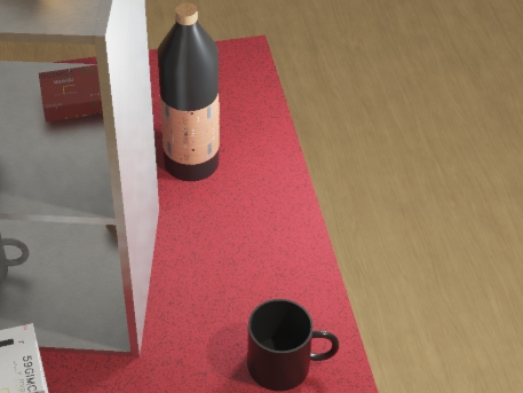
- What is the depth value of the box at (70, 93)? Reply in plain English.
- 1.44 meters from the camera.
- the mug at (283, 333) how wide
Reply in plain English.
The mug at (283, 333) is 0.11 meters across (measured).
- 0.11 meters
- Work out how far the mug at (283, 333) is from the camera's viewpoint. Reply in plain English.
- Depth: 1.54 meters.
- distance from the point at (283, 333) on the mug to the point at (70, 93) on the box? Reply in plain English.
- 0.44 meters
